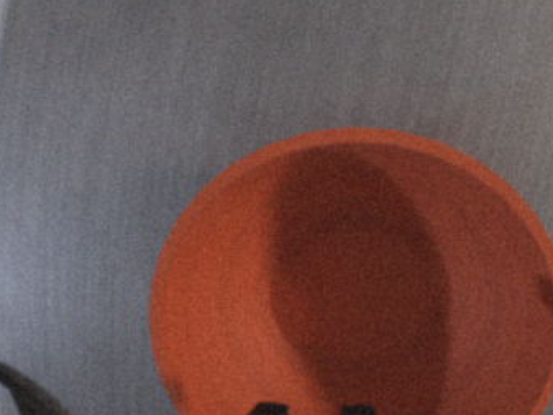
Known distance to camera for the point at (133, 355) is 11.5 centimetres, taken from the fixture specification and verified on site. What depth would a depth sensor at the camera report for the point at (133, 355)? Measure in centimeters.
11.5 centimetres
